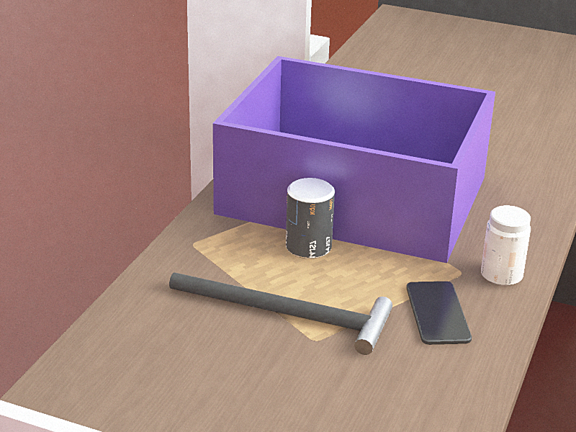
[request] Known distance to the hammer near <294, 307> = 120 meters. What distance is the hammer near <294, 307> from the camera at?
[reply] Roughly 1.62 meters. The 120 meters figure must have the wrong number or unit.
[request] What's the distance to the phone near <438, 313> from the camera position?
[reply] 1.64 meters
